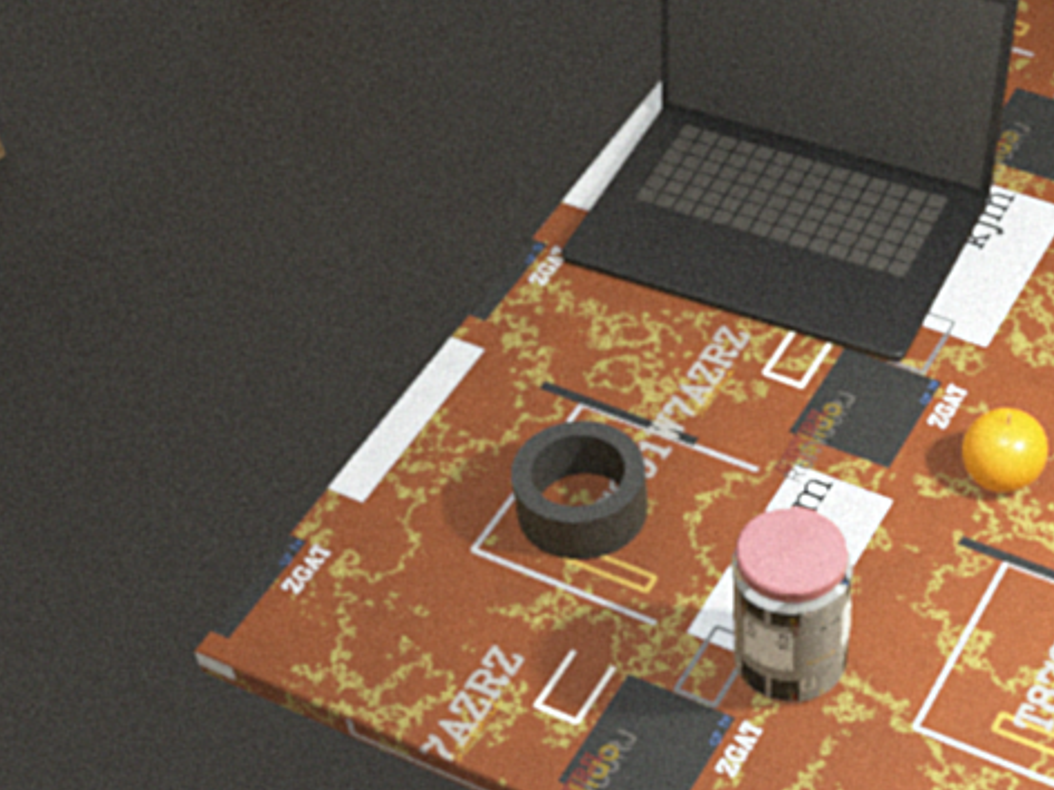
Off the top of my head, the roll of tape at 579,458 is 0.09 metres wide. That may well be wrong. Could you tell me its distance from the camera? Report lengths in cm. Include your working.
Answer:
Physical size ≈ 10.5 cm
Endpoints: (514, 490), (646, 490)
Size in the image = 646 - 514 = 132 px
Focal length ≈ 2050 px
Depth = focal length × physical size / size in the image = 2050 × 10.5 / 132 = 163.1 cm
